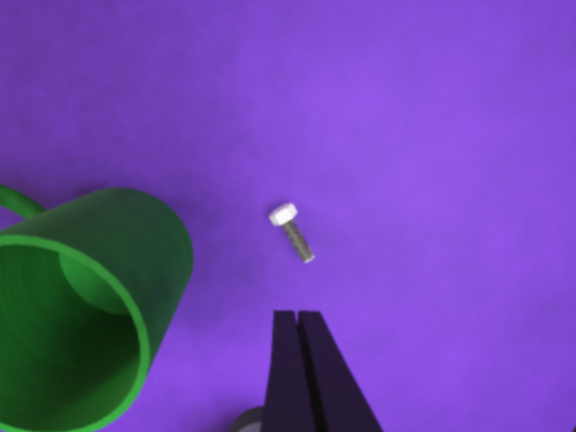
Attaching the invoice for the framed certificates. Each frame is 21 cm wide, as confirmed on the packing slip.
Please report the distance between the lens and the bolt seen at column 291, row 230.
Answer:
about 22 cm
